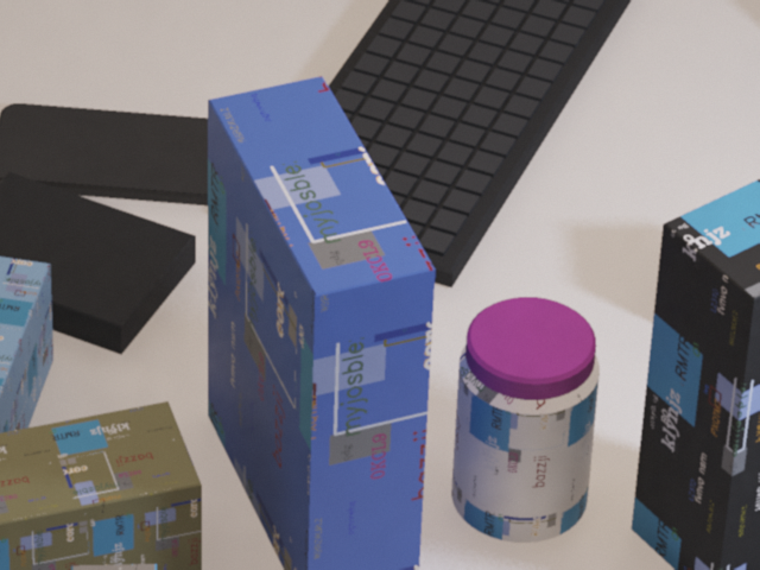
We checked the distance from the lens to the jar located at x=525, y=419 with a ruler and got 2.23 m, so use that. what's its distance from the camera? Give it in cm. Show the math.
Depth: about 223.0 cm (as stated)
No estimate is needed, so the answer is 223.0 cm.
